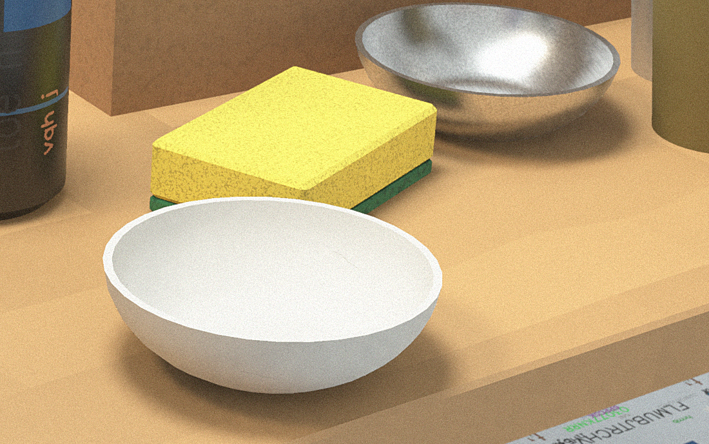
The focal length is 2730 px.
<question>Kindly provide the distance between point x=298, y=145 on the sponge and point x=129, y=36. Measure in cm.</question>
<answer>11.7 cm</answer>
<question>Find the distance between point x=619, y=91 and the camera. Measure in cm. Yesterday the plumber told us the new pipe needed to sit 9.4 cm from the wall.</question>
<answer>119.2 cm</answer>
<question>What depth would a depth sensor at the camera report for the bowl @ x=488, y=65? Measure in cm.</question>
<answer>118 cm</answer>
